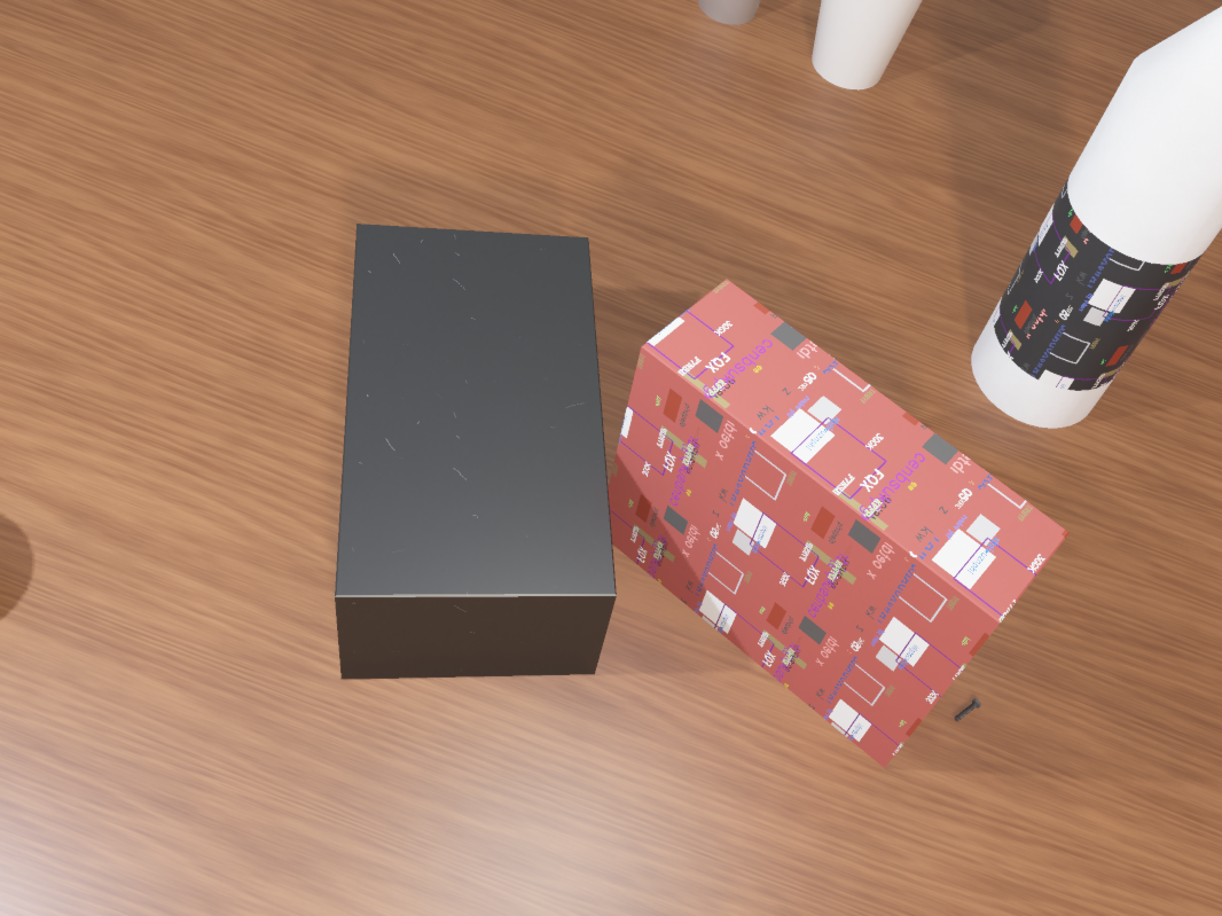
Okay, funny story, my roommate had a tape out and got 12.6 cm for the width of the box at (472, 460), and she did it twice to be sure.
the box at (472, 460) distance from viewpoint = 63.2 cm
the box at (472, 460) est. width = 12.6 cm
